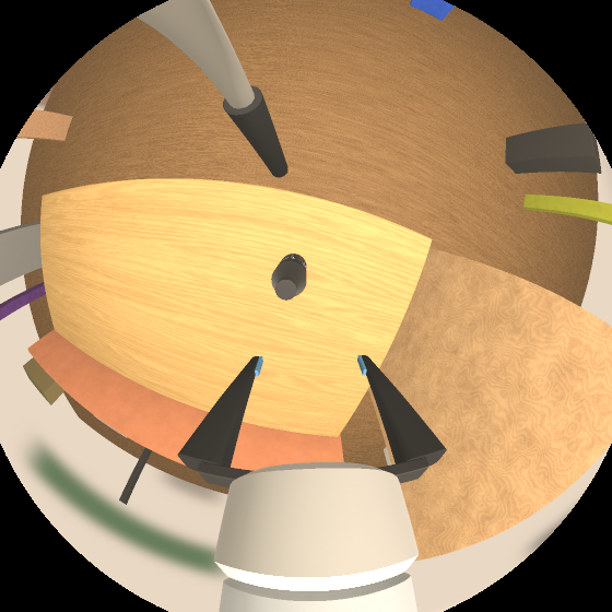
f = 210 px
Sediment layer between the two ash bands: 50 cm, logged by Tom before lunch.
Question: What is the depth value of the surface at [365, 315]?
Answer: 48.1 cm

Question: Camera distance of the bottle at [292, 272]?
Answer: 30.6 cm

